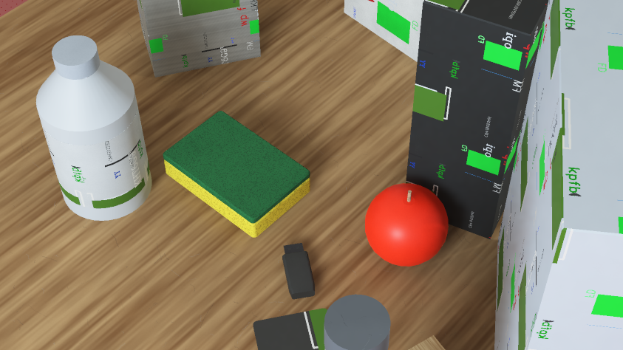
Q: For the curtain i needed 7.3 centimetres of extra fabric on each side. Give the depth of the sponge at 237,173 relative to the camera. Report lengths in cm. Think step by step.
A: Actual span ≈ 6.7 cm
Edges: (211, 206), (261, 138)
Span in the image = √((261 − 211)² + (206 − 138)²) = 84 px
Focal length ≈ 1050 px
Depth = focal length × actual span / span in the image = 1050 × 6.7 / 84 = 83.8 cm
